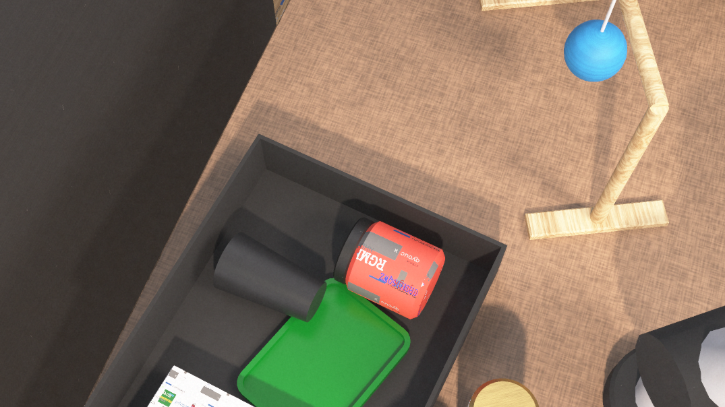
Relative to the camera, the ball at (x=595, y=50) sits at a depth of 963 mm.
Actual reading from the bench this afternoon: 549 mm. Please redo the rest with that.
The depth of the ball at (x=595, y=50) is 549 mm.
